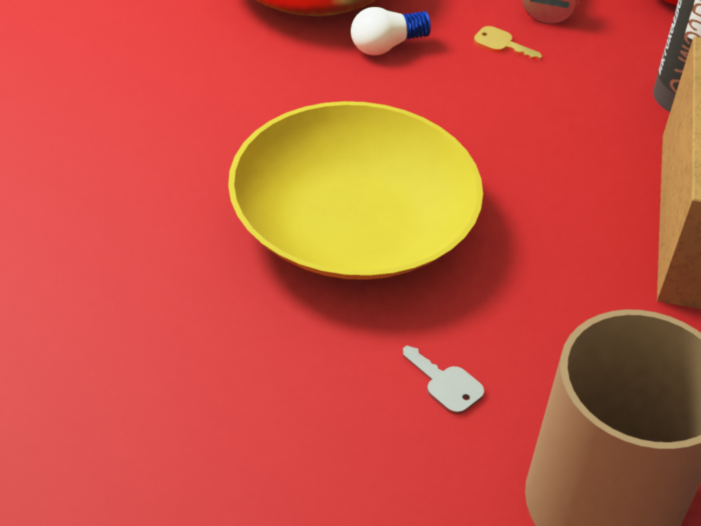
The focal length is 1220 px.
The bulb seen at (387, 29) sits 775 mm from the camera.
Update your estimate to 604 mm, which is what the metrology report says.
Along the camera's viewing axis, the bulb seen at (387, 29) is 604 mm out.
